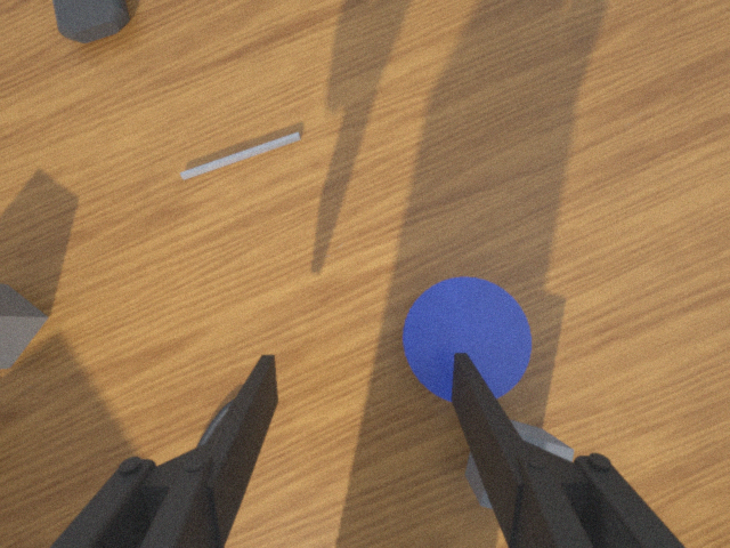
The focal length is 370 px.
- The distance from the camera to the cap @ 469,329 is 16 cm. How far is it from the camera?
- According to the information above, 16 cm.
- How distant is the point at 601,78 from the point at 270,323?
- It comes to 20.6 cm.
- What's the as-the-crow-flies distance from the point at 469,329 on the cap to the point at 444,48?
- It comes to 14.7 cm.
